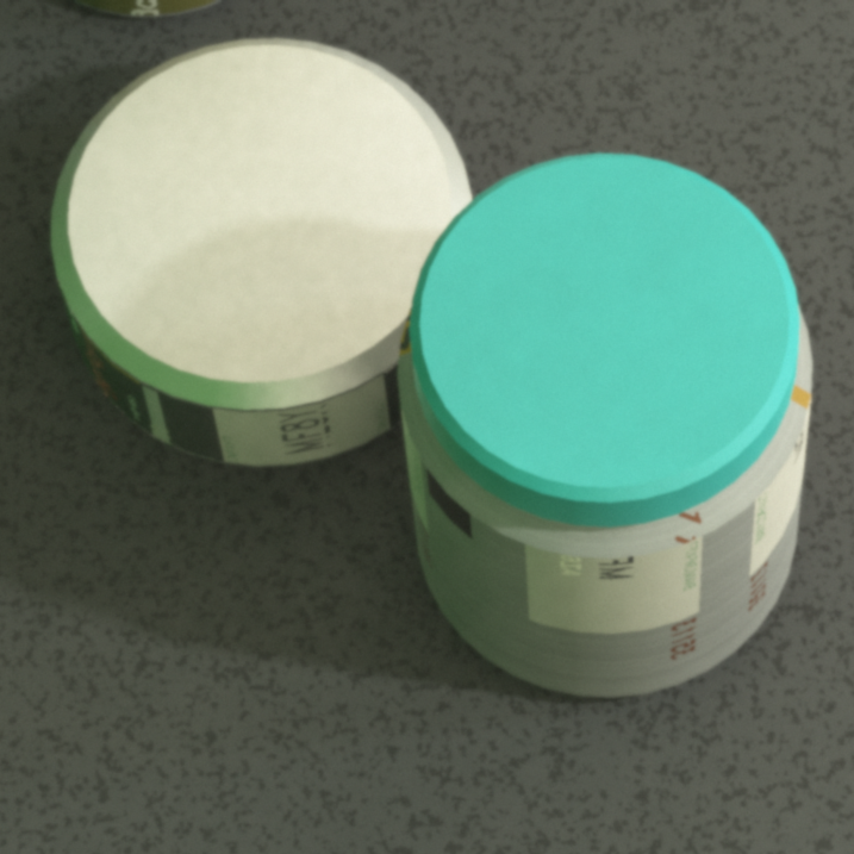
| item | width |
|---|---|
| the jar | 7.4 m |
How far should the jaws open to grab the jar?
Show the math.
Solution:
7.4 m can't be right, so I'll go by the picture.
Distance from the camera ≈ 70.8 cm
Edge pixels: (406, 447), (809, 402)
Span in pixels = √((809 − 406)² + (447 − 402)²) = 406 px
Focal length ≈ 3850 px
Real span = distance from the camera × span in pixels / focal length = 70.8 × 406 / 3850 = 7.5 cm
